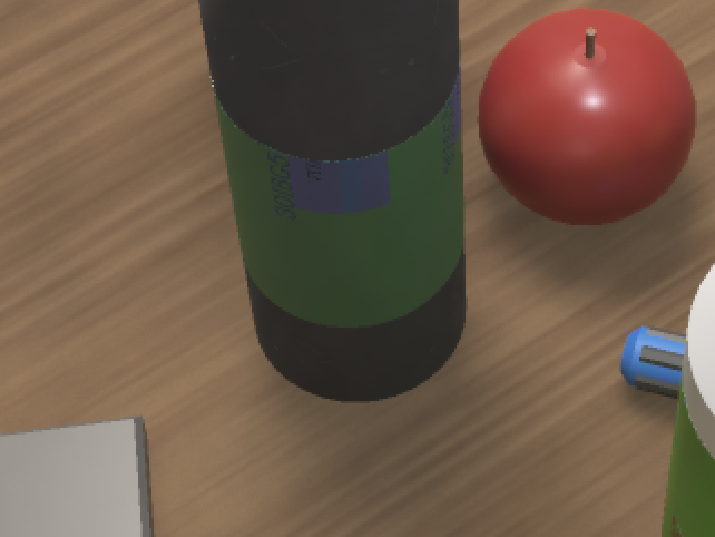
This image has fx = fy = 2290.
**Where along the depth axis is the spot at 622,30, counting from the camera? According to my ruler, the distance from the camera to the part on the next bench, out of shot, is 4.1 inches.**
Approx. 24.7 inches.

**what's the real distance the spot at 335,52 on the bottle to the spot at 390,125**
Approx. 1.1 inches.

